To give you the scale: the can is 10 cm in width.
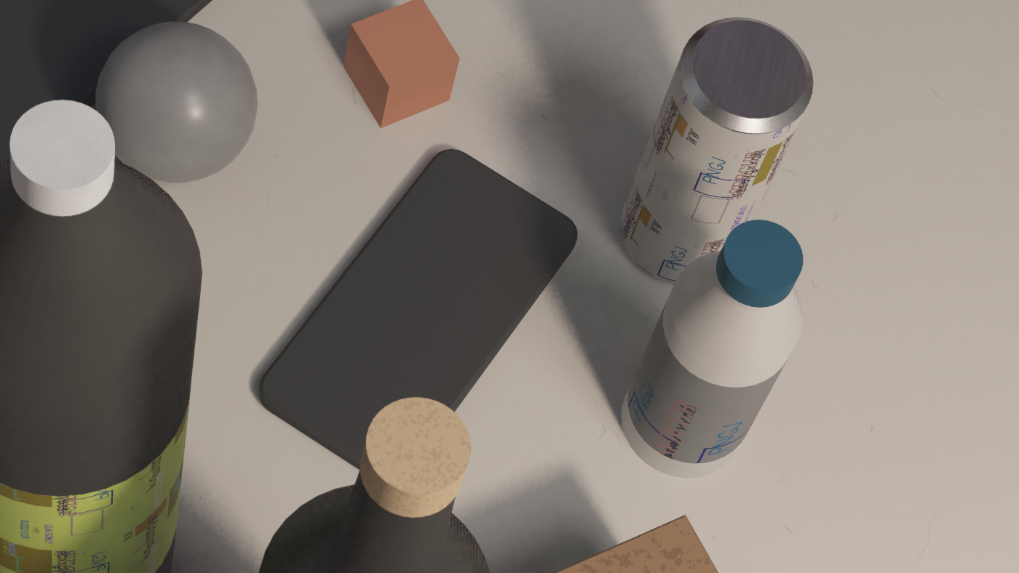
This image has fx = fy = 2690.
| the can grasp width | 10 cm |
